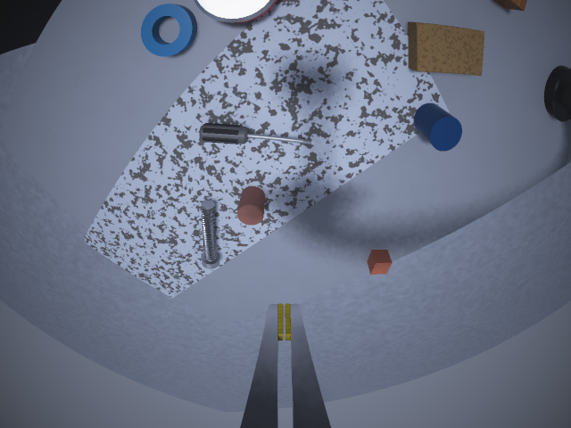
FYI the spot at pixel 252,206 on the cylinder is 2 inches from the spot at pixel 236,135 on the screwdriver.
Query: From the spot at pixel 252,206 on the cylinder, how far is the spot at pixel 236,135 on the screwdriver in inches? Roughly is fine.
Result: 2 inches, going by the figure you gave.
